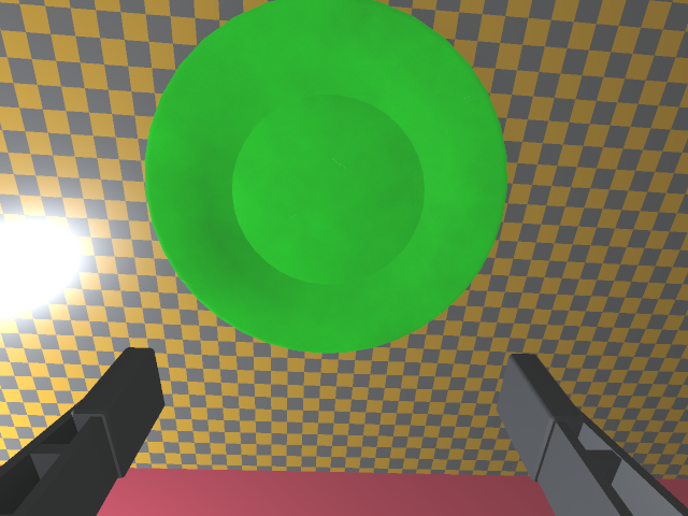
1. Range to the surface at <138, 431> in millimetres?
87 millimeters or so.
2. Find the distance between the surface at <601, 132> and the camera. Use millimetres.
263 millimeters, roughly.
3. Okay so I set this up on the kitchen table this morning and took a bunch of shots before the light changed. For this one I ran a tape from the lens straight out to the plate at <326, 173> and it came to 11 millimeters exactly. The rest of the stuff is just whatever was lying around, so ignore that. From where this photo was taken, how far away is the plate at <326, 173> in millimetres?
It looks closer to 264 millimeters, so I'd double-check that 11 millimeters.
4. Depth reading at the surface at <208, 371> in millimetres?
I'd estimate 330 millimeters.
